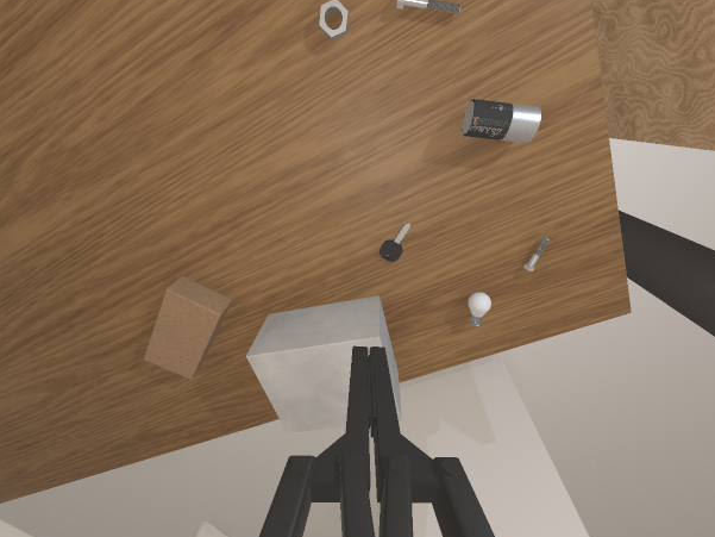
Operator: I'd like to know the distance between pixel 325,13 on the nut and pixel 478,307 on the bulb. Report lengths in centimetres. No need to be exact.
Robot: About 28 cm.
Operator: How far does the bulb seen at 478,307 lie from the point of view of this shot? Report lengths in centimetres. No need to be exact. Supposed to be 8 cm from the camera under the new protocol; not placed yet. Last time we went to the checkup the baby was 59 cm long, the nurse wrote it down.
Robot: About 31 cm.
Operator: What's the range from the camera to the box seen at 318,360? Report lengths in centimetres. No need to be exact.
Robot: About 29 cm.
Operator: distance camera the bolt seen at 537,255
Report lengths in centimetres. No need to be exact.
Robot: About 29 cm.
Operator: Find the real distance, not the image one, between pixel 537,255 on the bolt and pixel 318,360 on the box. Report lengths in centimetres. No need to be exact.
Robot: About 23 cm.
